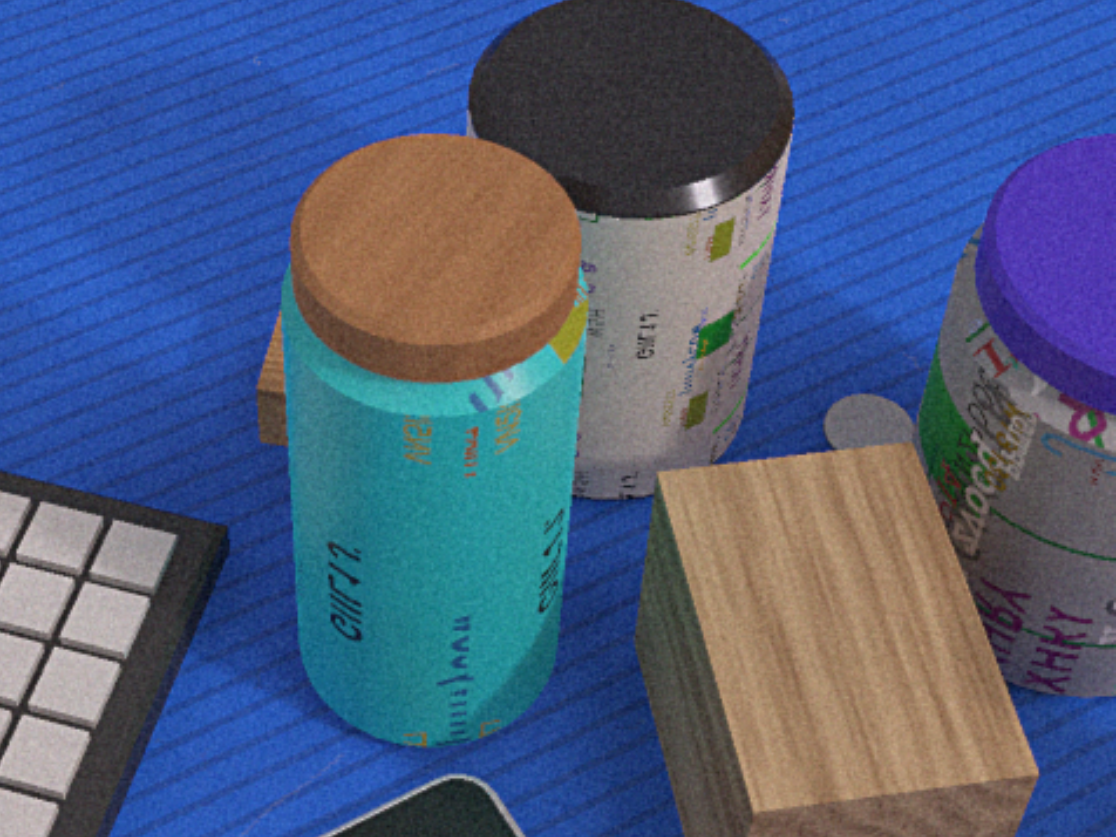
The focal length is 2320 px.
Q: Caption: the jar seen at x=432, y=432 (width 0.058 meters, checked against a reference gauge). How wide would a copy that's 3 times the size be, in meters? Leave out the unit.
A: 0.174
